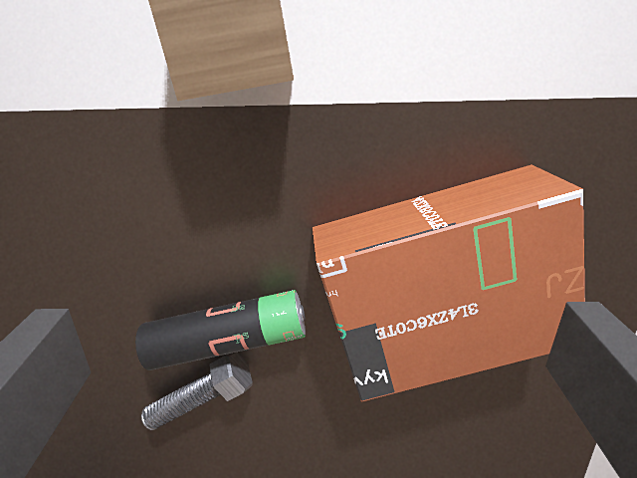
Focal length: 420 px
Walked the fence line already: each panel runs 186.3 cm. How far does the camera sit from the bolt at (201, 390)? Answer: I'd say 19.4 cm.
